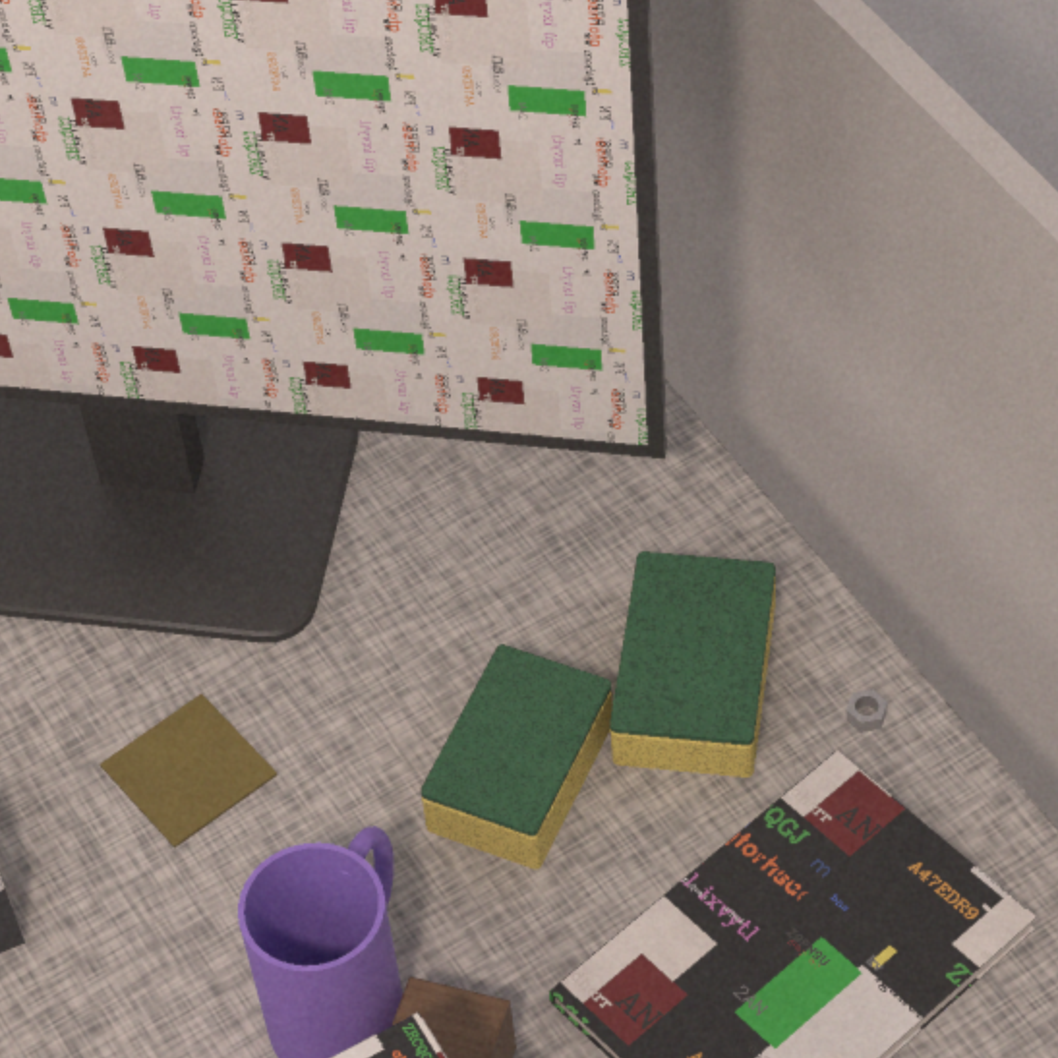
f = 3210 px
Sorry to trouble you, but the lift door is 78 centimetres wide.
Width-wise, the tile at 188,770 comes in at 7 centimetres.
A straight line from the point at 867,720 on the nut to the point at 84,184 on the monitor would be 49 centimetres long.
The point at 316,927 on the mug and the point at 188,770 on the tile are 15 centimetres apart.
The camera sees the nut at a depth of 168 centimetres.
